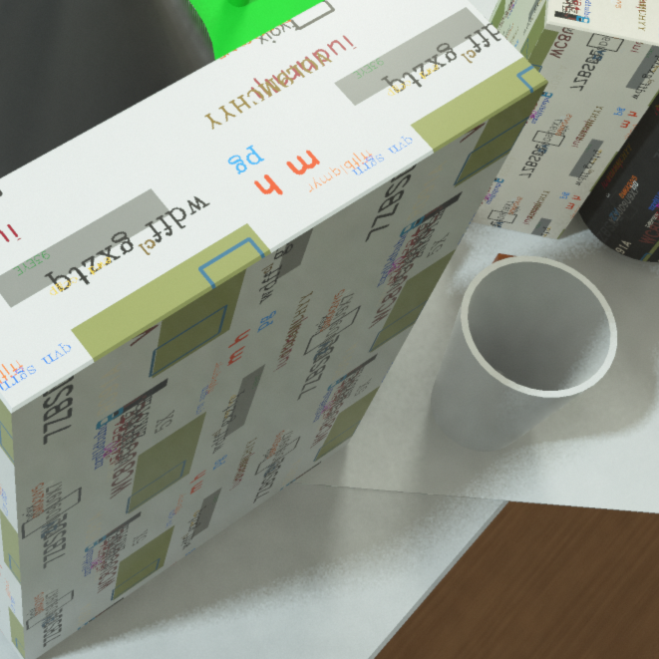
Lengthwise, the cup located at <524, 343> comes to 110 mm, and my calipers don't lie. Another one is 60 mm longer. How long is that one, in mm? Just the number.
170
